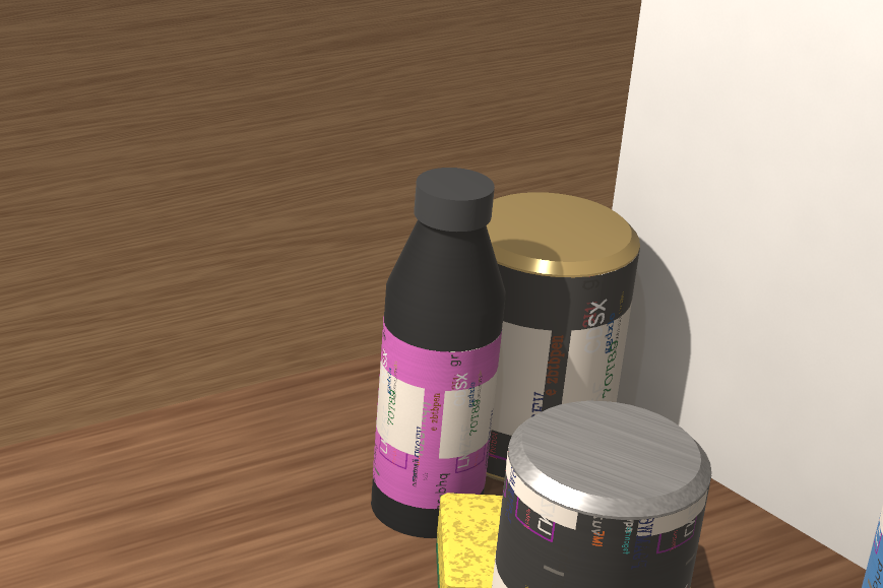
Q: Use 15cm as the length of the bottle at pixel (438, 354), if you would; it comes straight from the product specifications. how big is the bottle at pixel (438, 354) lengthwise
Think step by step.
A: Physical span ≈ 15.0 cm, as given
So the length is 15.0 cm.
